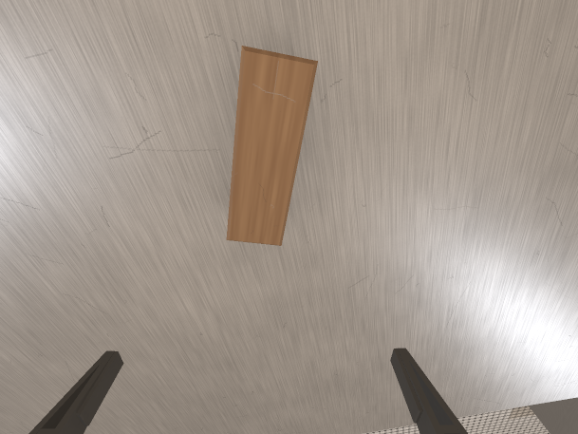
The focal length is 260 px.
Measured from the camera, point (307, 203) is 152 mm away.
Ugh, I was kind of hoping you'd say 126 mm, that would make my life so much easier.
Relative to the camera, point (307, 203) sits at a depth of 152 mm.
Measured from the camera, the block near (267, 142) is 103 mm away.
